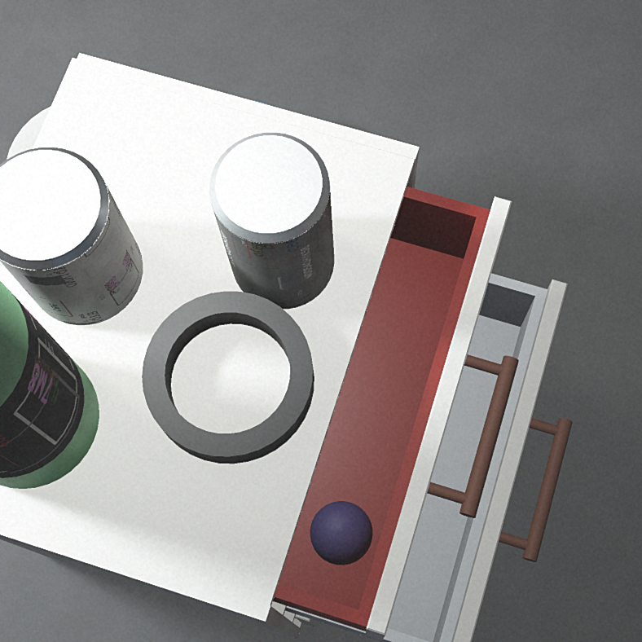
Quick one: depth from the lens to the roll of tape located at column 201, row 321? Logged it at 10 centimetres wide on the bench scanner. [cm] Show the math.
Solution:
Real span = 10.0 cm (given)
Opposite edges: (143, 389), (312, 365)
Apparent span = sqrt((312 - 143)^2 + (389 - 365)^2) = 171 px
Focal length: about 1100 px
Distance = focal length * real span / apparent span = 1100 * 10.0 / 171 = 64.3 cm
